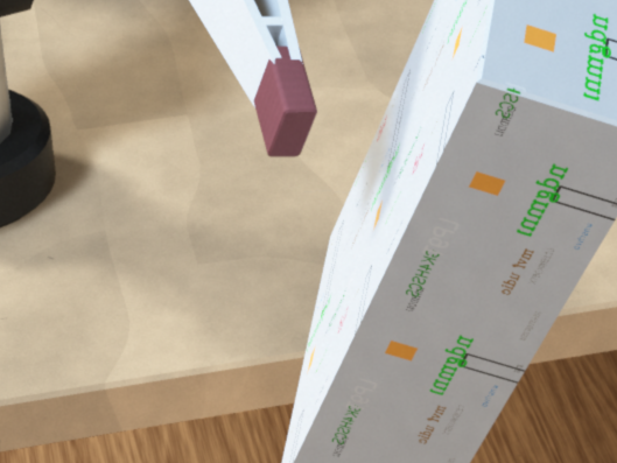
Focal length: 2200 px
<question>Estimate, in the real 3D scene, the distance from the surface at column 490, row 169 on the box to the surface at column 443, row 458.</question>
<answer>Approximately 11 cm.</answer>
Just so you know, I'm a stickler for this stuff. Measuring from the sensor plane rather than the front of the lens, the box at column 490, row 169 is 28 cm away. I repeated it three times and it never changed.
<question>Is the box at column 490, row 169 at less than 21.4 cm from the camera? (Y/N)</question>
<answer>N.</answer>
